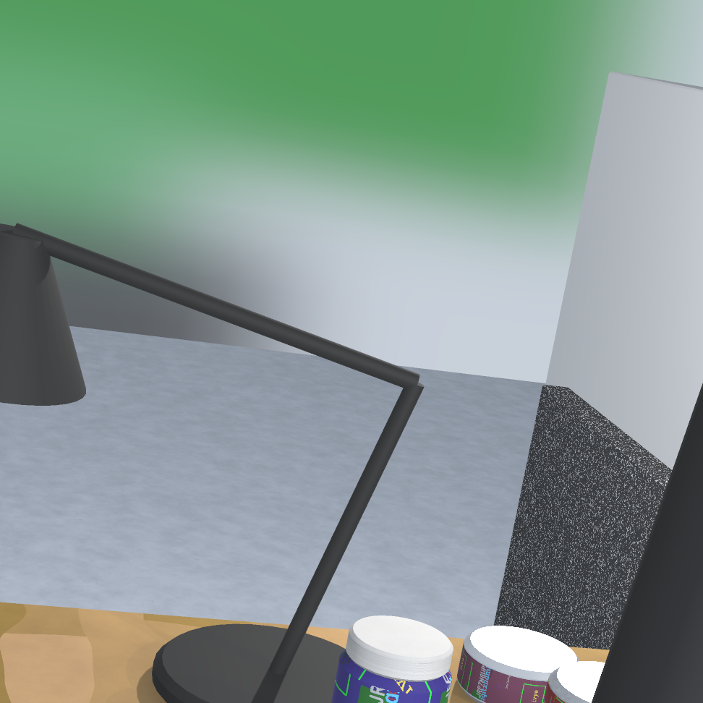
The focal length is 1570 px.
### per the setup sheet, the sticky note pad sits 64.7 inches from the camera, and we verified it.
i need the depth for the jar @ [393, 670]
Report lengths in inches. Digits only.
34.7

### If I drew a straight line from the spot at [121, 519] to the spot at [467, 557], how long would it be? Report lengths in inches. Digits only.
32.3

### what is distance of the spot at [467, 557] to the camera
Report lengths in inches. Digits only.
146.7

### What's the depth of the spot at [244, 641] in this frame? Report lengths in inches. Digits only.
42.7

